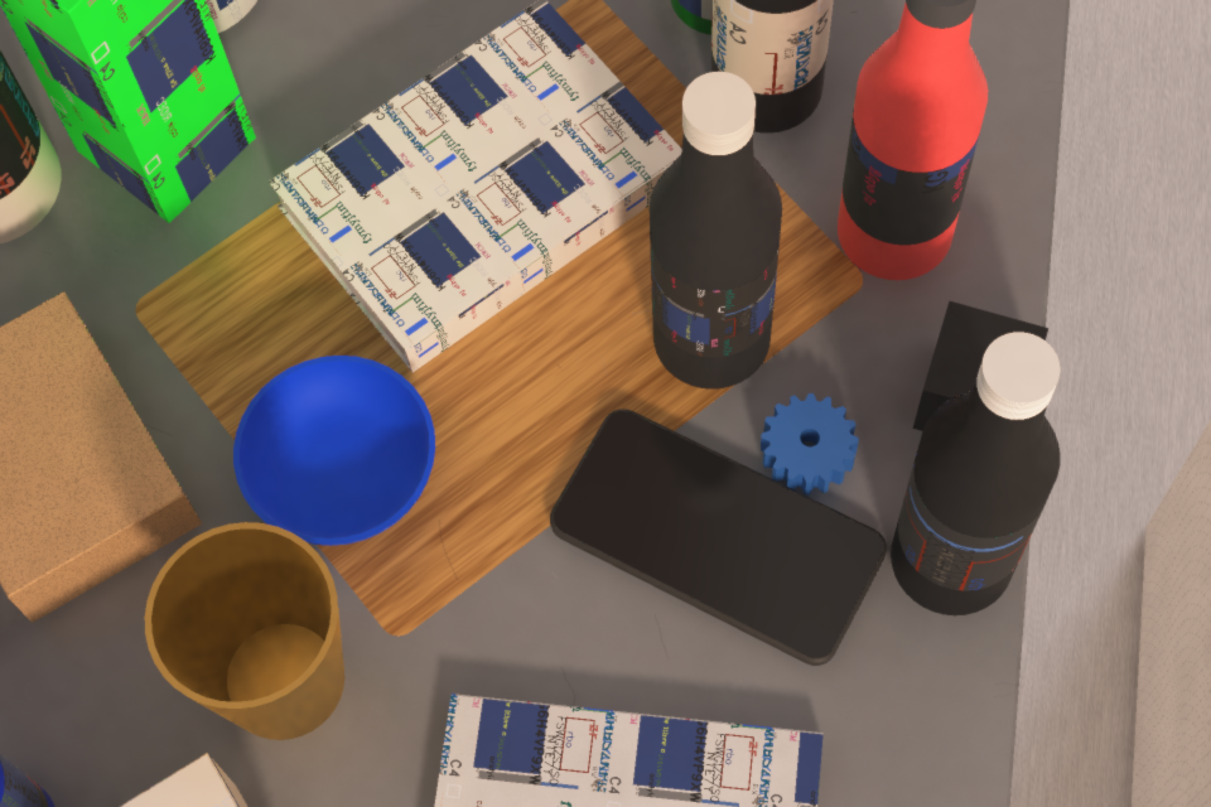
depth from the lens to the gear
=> 1061 millimetres
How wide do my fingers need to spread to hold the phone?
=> 74 millimetres
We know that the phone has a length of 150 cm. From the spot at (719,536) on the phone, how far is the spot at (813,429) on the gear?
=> 71 millimetres
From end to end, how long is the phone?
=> 150 cm can't be right. It looks like about 154 millimetres.
